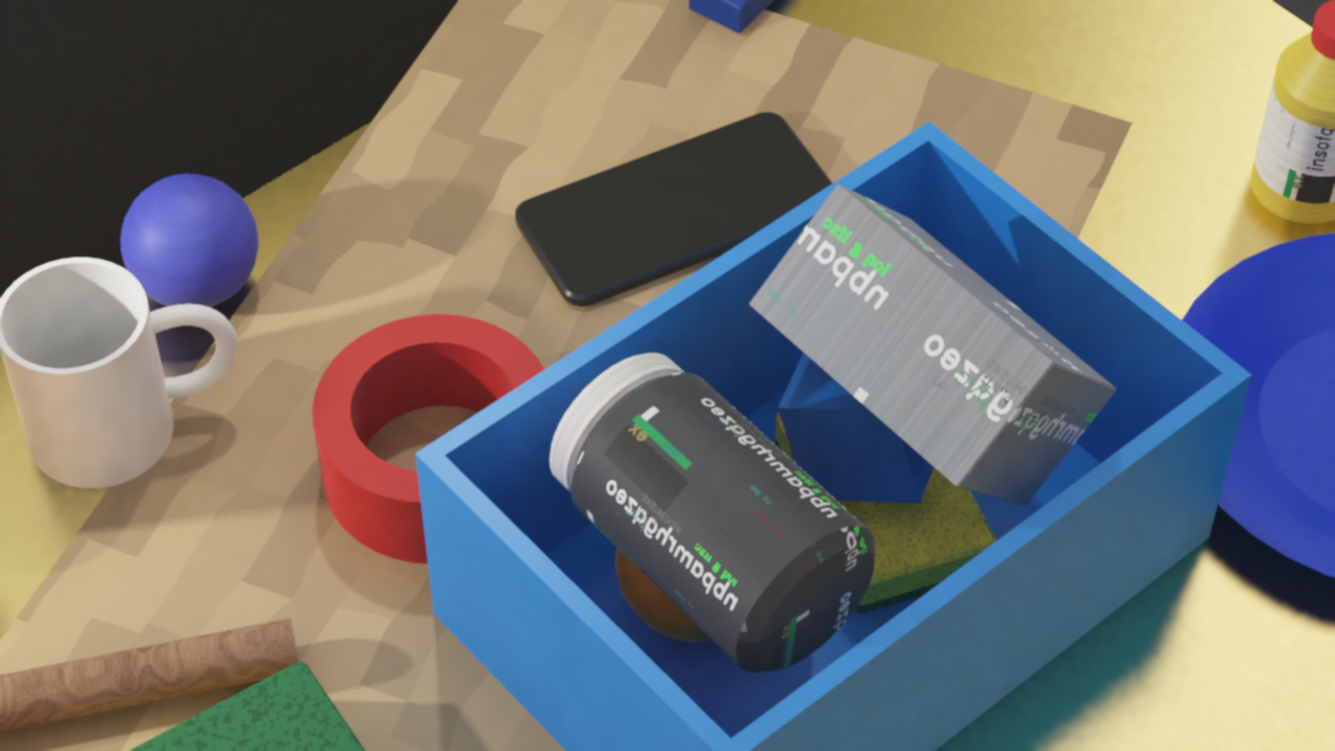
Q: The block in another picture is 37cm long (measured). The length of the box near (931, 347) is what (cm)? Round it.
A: 15
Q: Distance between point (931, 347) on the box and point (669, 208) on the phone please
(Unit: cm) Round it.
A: 28
